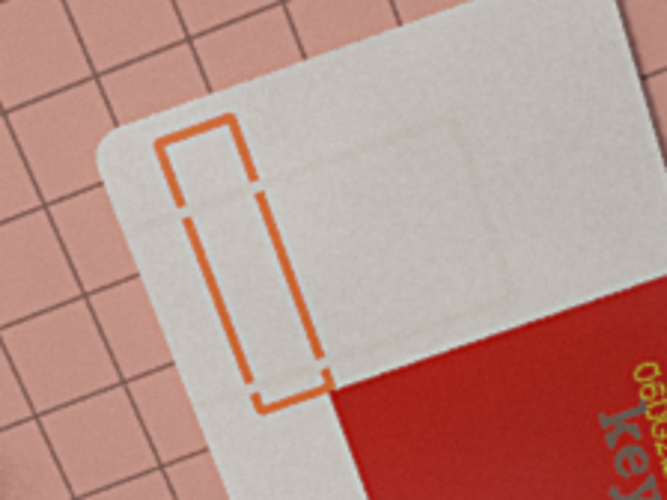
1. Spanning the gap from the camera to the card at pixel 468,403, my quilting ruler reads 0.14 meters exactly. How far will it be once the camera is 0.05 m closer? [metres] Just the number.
0.09
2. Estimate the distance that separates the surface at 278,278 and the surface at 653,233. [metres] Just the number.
0.039
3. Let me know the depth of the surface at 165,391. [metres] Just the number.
0.14
